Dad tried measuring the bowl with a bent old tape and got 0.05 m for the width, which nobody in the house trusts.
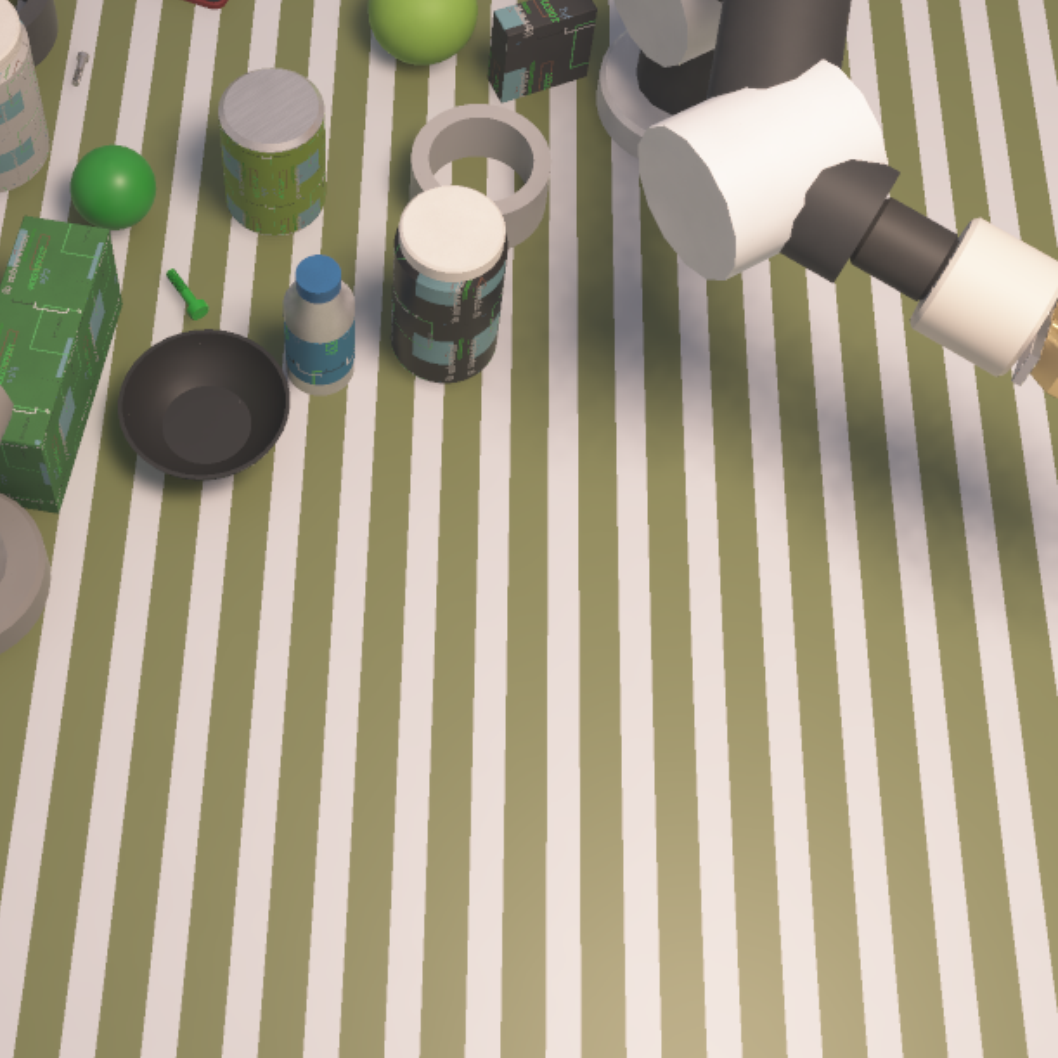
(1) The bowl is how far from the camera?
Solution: ~1.38 m
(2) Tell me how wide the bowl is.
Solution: ~0.11 m
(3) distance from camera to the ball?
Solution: ~1.41 m
